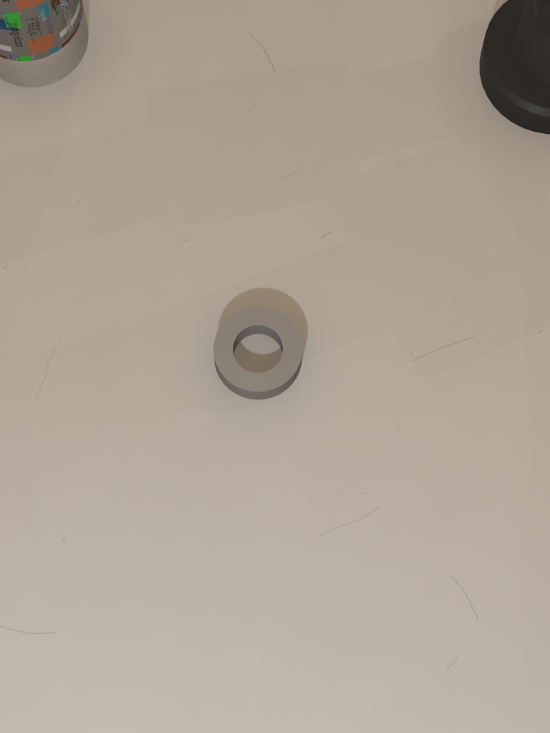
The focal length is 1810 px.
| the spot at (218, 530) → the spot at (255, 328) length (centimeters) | 13.2 |
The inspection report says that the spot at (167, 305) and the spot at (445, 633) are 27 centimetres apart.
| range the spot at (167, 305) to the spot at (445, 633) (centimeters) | 27 |
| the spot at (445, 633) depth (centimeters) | 109.3 |
